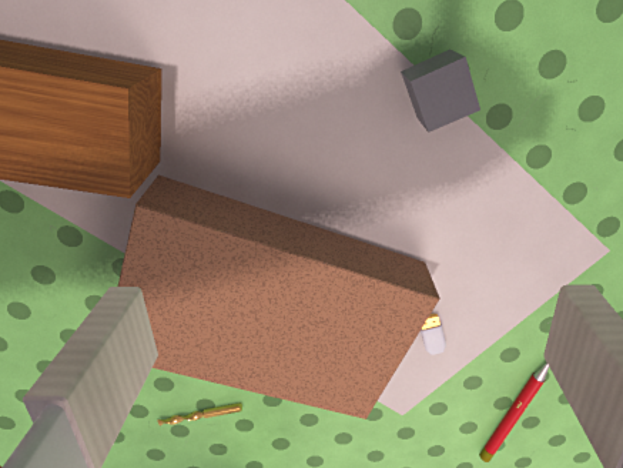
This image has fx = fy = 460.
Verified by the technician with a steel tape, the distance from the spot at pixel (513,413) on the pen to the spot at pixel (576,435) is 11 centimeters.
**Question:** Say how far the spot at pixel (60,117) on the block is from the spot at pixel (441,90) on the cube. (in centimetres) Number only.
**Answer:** 24.6

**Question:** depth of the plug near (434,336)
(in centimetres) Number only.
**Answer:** 45.4

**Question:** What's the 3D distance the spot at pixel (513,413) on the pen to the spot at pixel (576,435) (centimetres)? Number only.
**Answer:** 11

